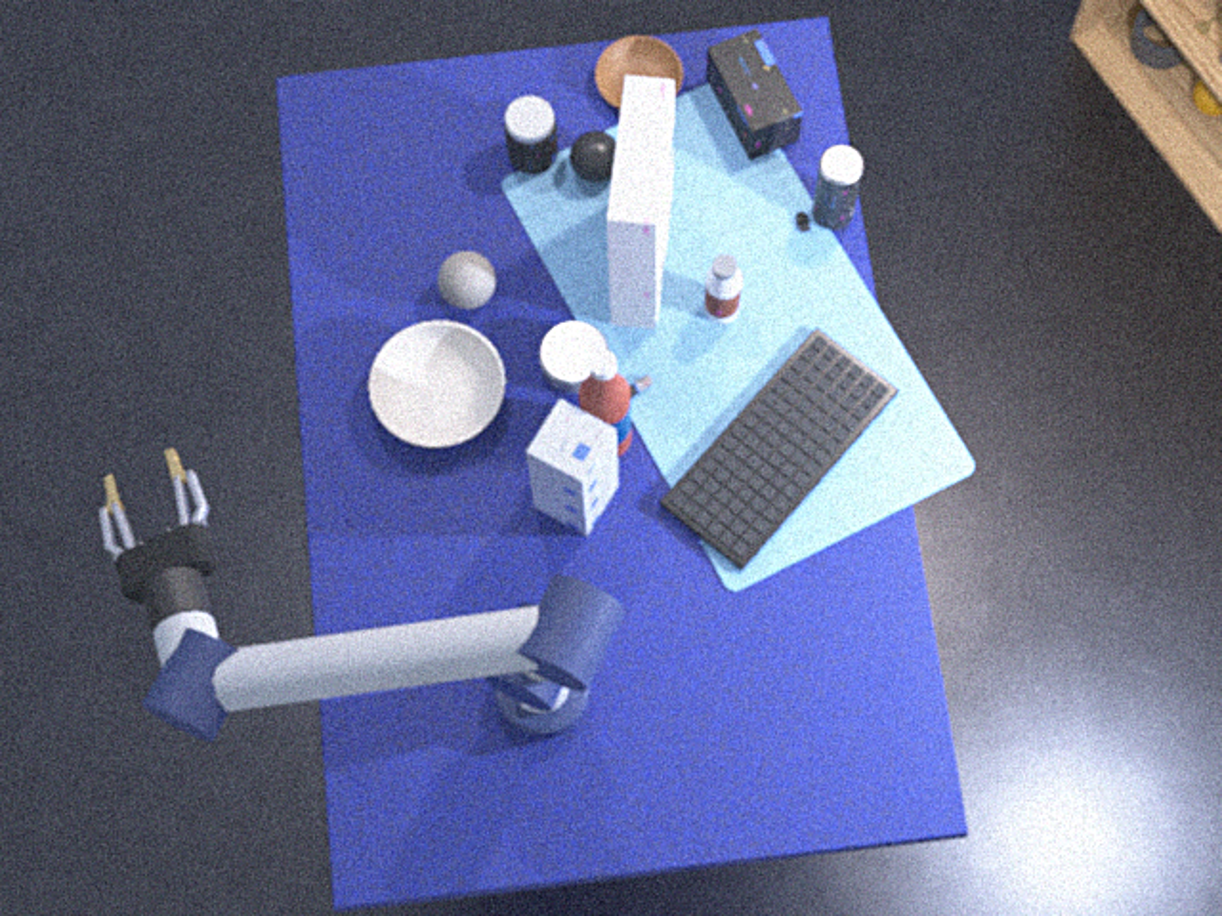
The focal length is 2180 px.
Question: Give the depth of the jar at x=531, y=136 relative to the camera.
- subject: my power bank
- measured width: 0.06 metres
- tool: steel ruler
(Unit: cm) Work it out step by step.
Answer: Actual span ≈ 6.2 cm
Edges: (506, 136), (556, 136)
Apparent span = 556 - 506 = 50 px
Depth = focal length × actual span / apparent span = 2180 × 6.2 / 50 = 270.3 cm
